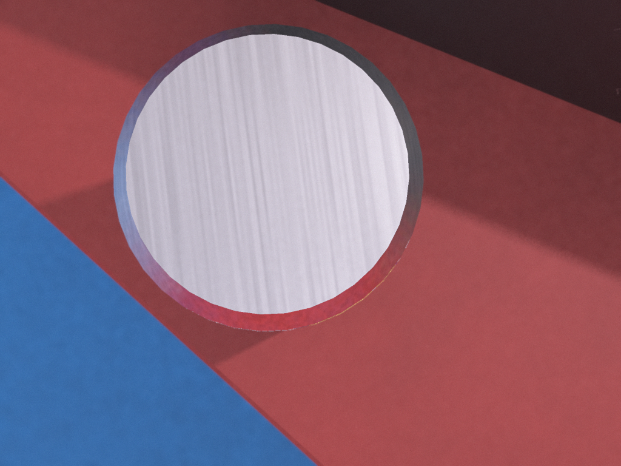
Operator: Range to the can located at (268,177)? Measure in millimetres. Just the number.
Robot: 168
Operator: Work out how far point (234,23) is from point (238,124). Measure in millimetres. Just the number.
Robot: 130
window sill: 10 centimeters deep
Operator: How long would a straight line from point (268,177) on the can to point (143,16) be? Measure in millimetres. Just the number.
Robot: 149
